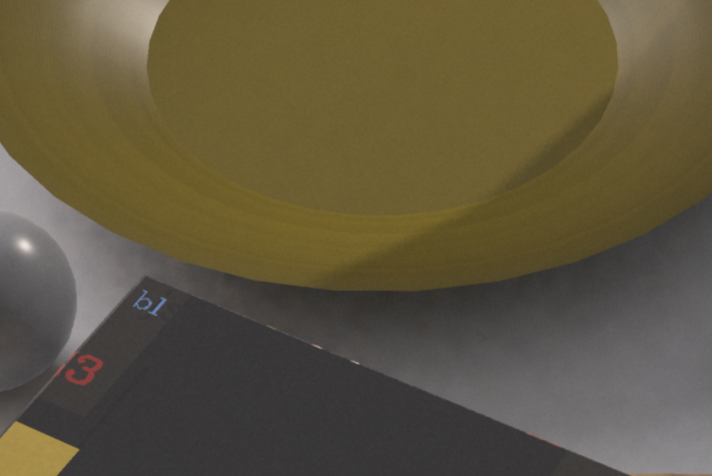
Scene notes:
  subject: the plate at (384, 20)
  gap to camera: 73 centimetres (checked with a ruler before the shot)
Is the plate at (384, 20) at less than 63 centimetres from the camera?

nope

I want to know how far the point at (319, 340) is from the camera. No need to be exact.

roughly 66 centimetres

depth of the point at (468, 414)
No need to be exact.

roughly 42 centimetres

